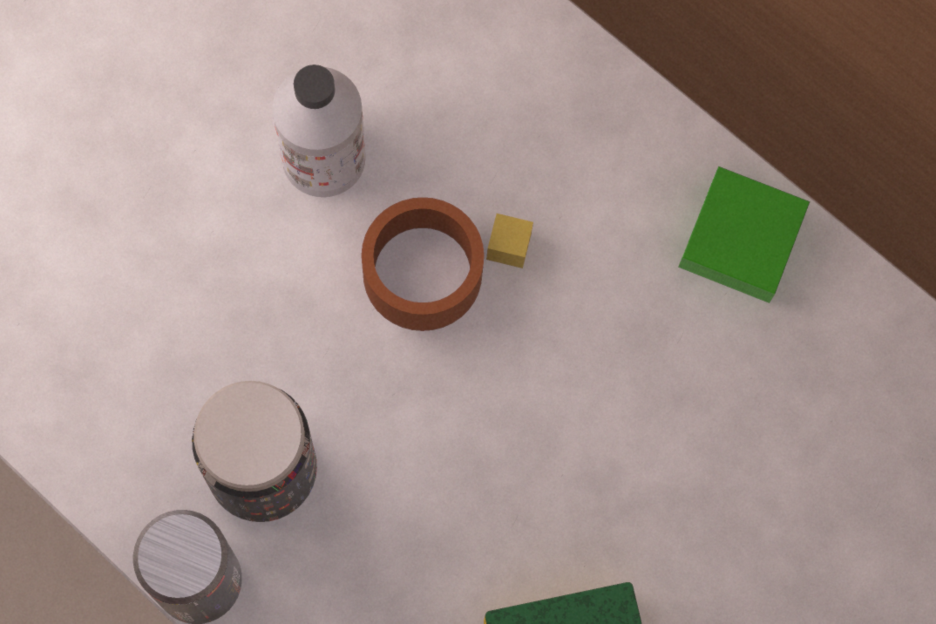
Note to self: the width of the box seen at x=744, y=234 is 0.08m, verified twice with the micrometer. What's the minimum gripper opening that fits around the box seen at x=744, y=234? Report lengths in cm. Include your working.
Real size ≈ 8.0 cm (from the question)
There's nothing to calculate: the width is 8.0 cm.
